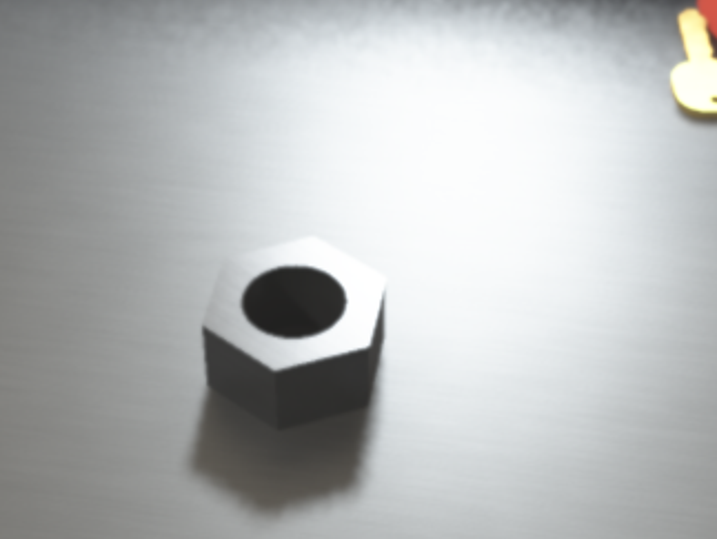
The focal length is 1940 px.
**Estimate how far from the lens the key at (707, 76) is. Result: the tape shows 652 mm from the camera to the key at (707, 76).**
The scene depth at the key at (707, 76) is 652 mm.

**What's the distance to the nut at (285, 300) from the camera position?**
The camera is separated from the nut at (285, 300) by 563 mm.

